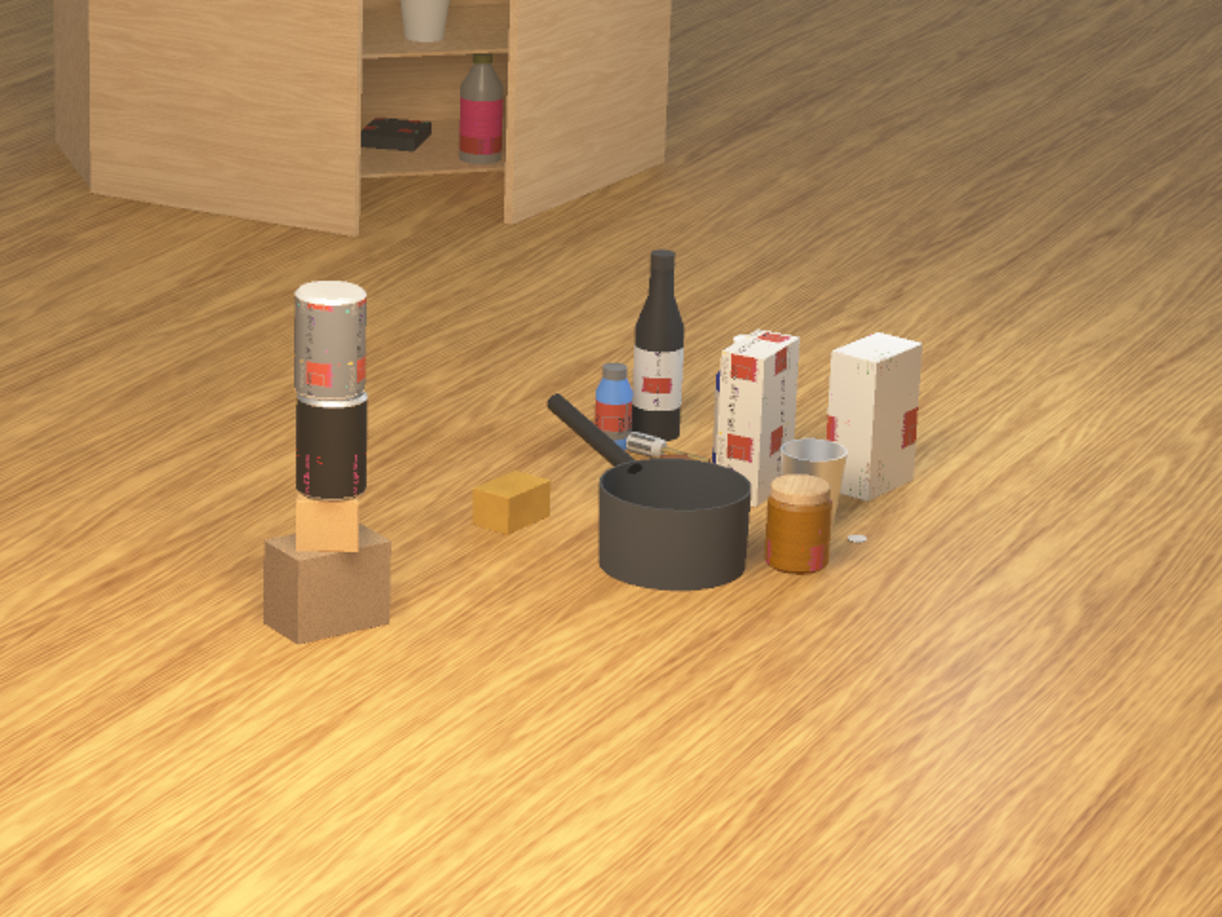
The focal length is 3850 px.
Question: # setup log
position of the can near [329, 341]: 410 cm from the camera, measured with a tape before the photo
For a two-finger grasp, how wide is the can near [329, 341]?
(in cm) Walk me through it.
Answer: Depth ≈ 410.0 cm, as given
Opposite edges: (294, 341), (365, 341)
Span in the image = 365 - 294 = 71 px
Physical span = depth * span in the image / focal length = 410.0 * 71 / 3850 = 7.6 cm
